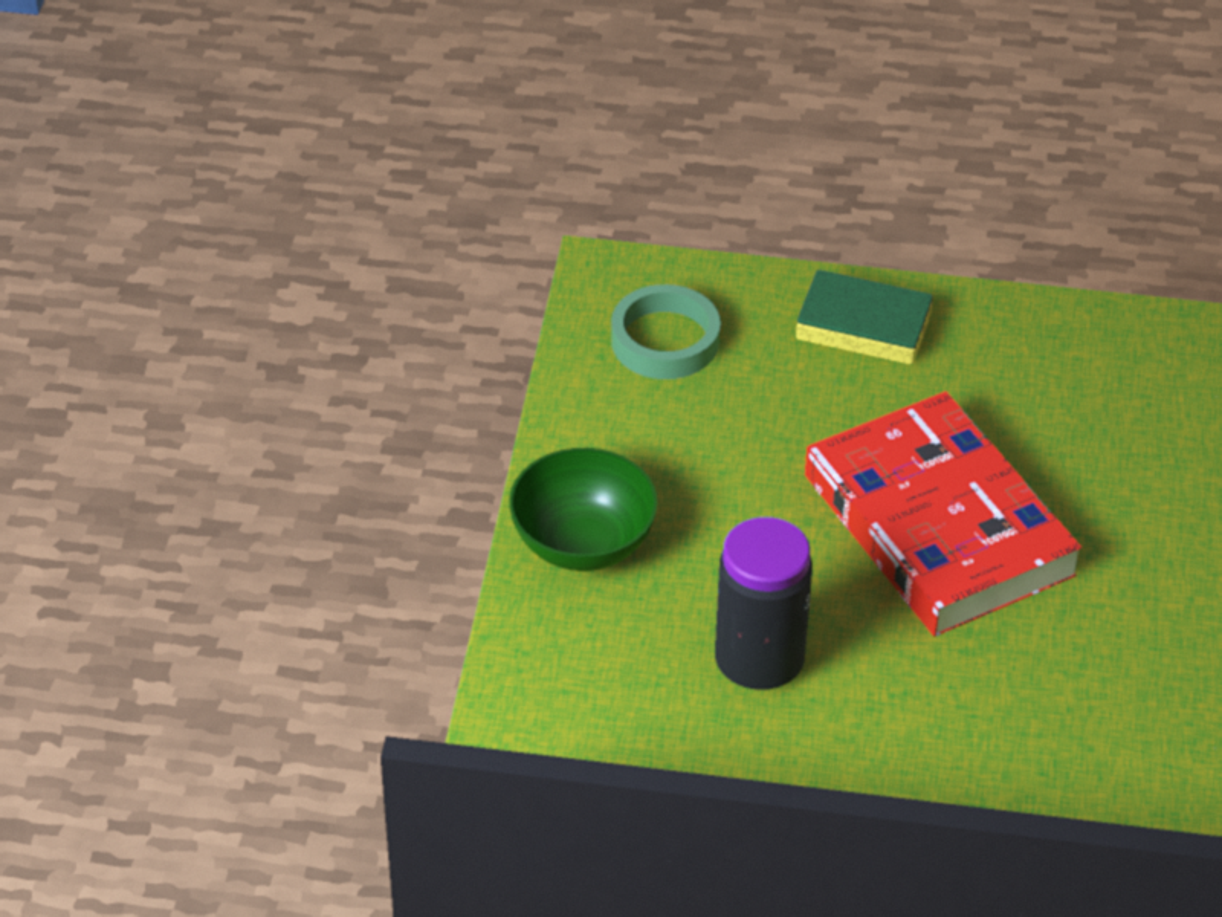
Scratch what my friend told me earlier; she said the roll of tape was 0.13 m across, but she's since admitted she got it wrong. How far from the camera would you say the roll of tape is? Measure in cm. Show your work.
Real span ≈ 9.5 cm
Endpoints: (611, 331), (718, 331)
Apparent span = 718 − 611 = 107 px
Focal length ≈ 2930 px
Depth = focal length × real span / apparent span = 2930 × 9.5 / 107 = 260.1 cm
